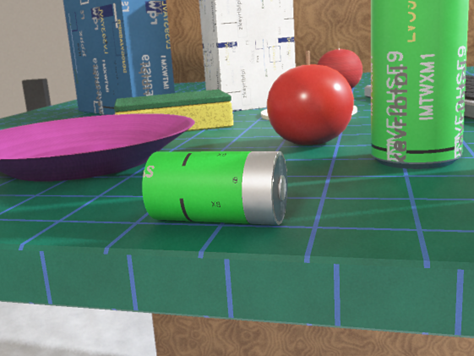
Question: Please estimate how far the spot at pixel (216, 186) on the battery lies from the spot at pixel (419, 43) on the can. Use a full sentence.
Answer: A straight line from the spot at pixel (216, 186) on the battery to the spot at pixel (419, 43) on the can would be 14.9 centimetres long.

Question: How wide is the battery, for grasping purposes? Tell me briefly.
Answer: Width-wise, the battery comes in at 3.2 centimetres.

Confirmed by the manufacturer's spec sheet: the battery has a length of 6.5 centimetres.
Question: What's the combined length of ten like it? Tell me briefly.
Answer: Going by the figure you gave, it's 65 centimetres.

